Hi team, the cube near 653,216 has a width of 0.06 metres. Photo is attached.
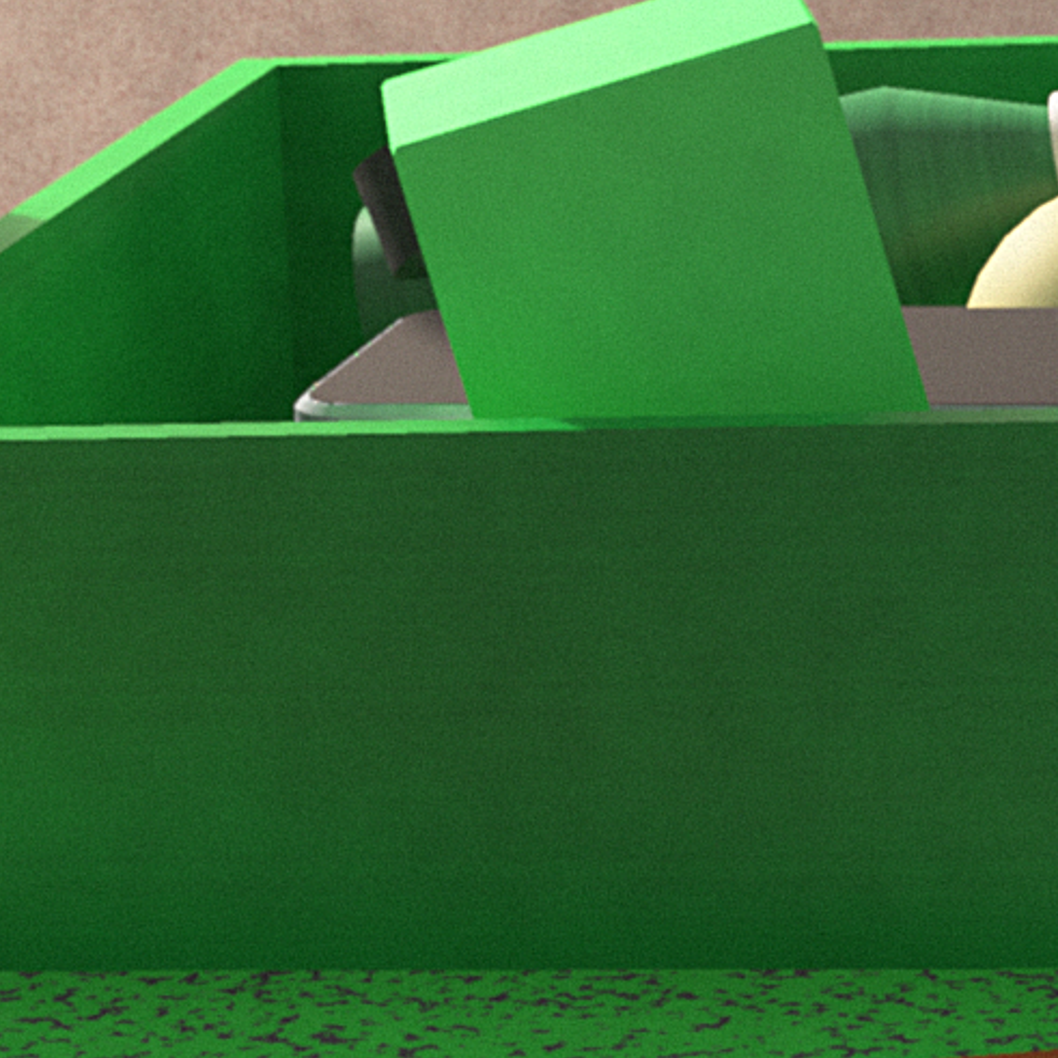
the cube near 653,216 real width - 0.06 metres.
